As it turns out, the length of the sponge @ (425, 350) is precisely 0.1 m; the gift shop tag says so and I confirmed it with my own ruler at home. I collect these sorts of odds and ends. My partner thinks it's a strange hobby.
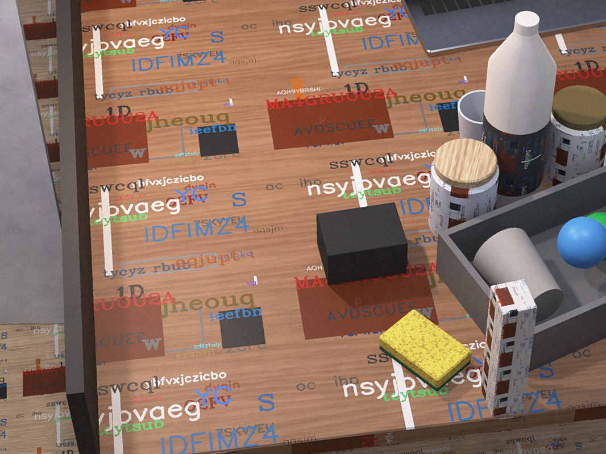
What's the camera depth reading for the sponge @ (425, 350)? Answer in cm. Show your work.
Actual size = 10.0 cm (as stated)
Endpoints: (393, 325), (457, 373)
Apparent size = √((457 − 393)² + (373 − 325)²) = 80 px
Focal length ≈ 1550 px
Distance = focal length × actual size ÷ apparent size = 1550 × 10.0 ÷ 80 = 193.8 cm
